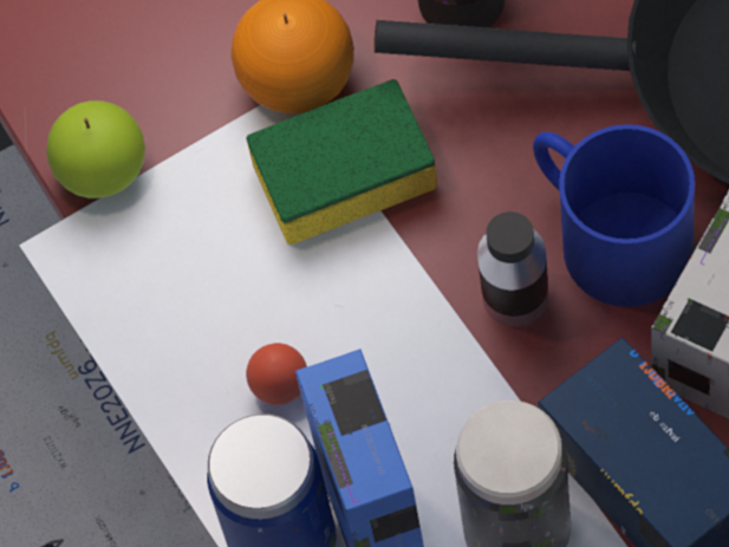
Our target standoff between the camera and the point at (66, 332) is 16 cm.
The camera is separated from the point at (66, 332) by 288 cm.
